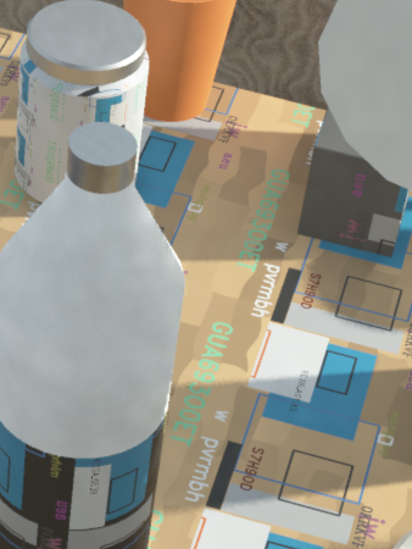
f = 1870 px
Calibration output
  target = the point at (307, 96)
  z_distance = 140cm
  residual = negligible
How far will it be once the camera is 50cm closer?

90cm

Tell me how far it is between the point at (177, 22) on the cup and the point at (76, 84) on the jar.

about 9.9cm

